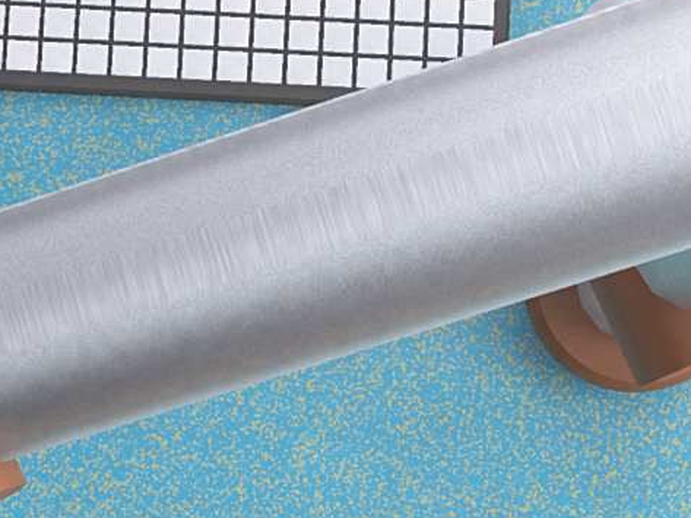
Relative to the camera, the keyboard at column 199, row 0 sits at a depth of 1.226 meters.
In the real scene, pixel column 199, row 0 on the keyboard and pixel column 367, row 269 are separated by 0.646 meters, point to point.
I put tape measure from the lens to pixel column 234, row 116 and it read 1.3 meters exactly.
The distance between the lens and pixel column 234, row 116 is 1.3 meters.
